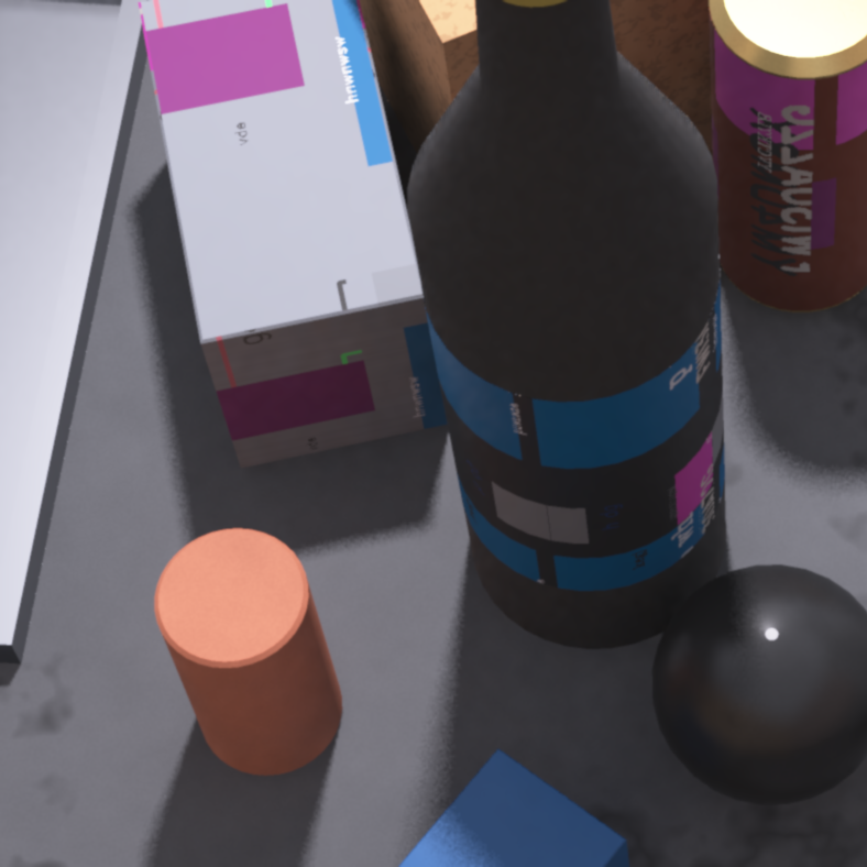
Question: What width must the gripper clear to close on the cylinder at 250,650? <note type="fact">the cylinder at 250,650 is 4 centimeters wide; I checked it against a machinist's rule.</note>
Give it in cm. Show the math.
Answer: Actual size = 4.0 cm (as stated)
There's nothing to calculate: the width is 4.0 cm.
